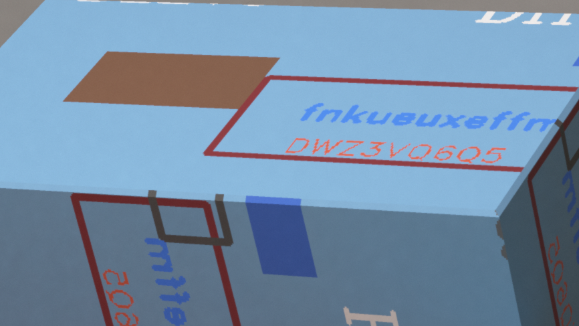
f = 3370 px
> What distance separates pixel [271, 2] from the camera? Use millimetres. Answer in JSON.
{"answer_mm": 2674}
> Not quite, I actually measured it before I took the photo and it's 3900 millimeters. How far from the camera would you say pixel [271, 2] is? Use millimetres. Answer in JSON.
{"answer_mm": 3900}
